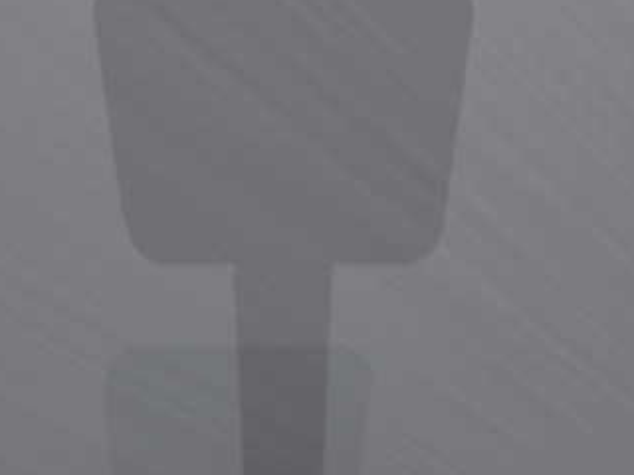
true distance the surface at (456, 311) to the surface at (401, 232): 18 millimeters
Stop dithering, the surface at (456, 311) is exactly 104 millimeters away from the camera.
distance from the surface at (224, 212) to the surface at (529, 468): 79 millimeters
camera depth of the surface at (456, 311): 104 millimeters
